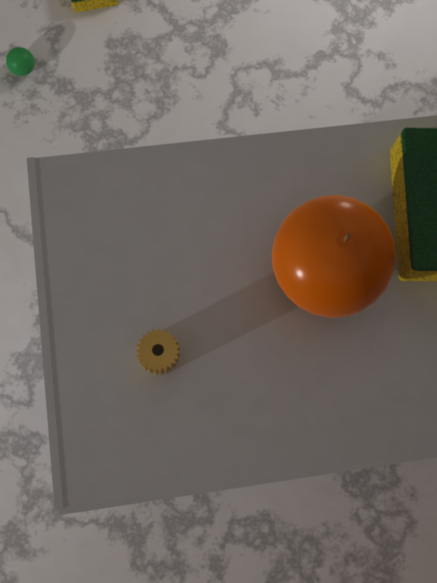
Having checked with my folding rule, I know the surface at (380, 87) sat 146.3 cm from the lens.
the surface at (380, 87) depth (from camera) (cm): 146.3
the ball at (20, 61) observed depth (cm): 138.7
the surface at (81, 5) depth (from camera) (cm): 145.2
